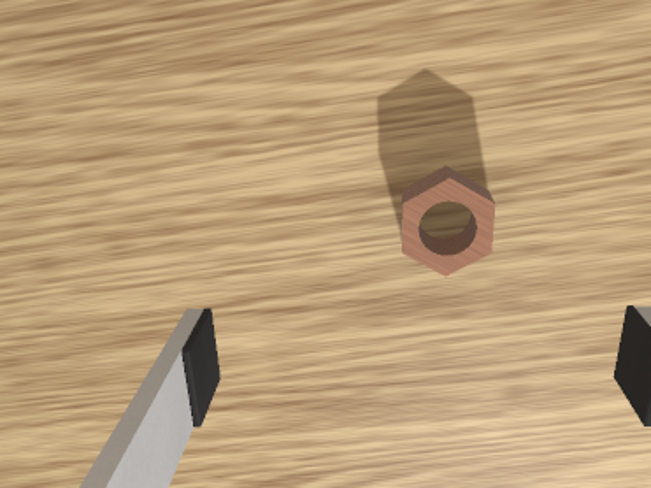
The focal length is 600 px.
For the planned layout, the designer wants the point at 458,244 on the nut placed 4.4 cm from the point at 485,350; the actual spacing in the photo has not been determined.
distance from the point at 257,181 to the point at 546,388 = 17.8 cm
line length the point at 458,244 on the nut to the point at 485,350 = 6.5 cm
